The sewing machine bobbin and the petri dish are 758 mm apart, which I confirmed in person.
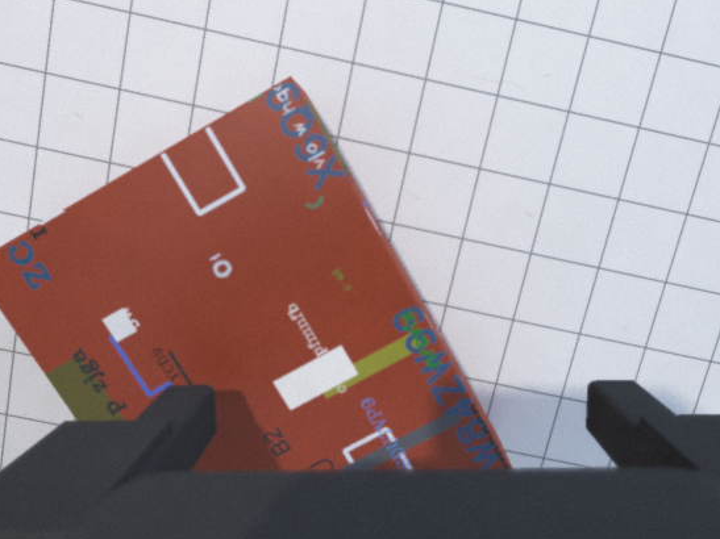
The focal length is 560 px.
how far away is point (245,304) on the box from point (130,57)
96 mm
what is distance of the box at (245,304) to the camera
167 mm
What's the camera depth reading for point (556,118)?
192 mm
